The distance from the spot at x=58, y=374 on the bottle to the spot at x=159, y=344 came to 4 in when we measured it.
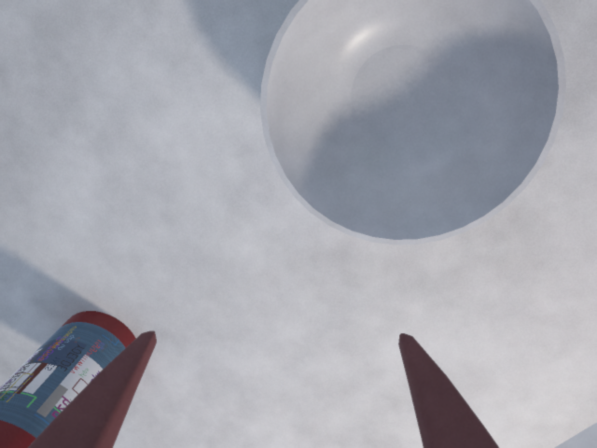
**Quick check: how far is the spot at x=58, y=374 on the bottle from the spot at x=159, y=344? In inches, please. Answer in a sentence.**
I get 4 in.

